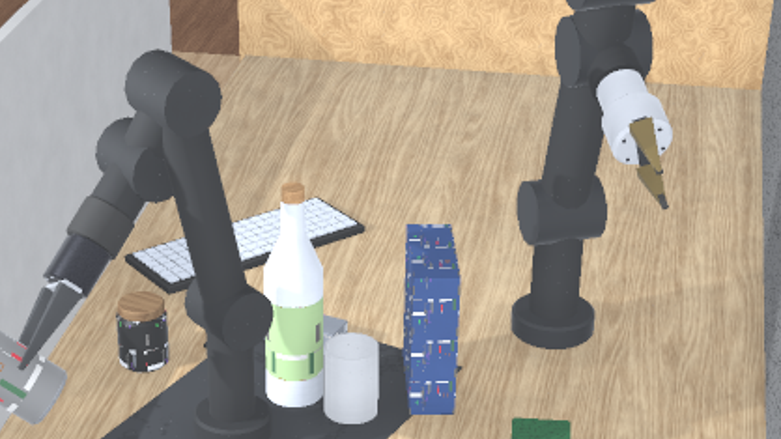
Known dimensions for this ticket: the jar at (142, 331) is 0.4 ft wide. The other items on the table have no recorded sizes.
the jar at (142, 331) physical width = 0.4 ft
